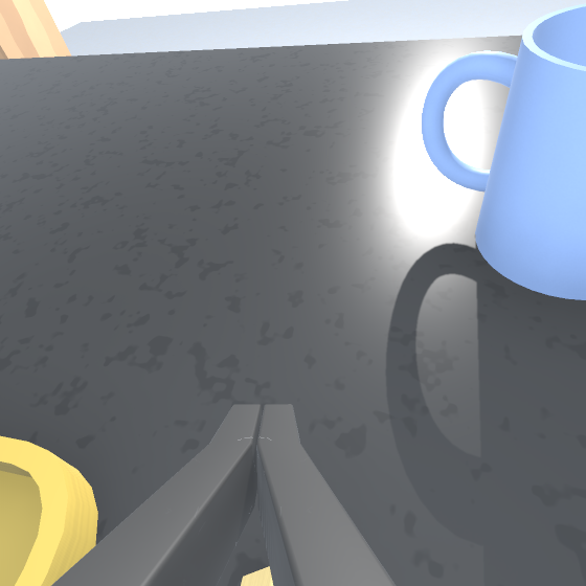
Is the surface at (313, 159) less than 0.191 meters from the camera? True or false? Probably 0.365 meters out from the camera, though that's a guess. false
